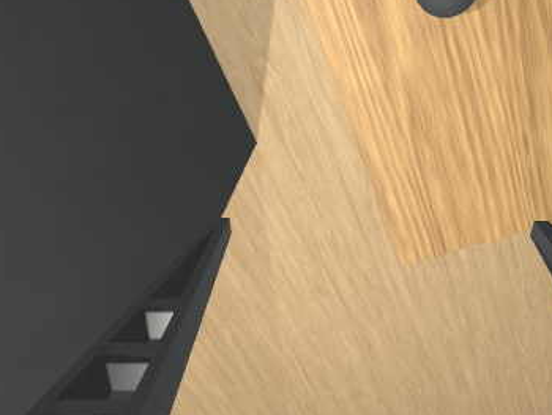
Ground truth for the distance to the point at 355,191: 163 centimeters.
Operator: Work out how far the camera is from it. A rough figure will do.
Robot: 163 centimeters
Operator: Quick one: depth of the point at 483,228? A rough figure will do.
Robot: 61 centimeters
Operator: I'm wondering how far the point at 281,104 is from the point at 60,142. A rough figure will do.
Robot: 89 centimeters
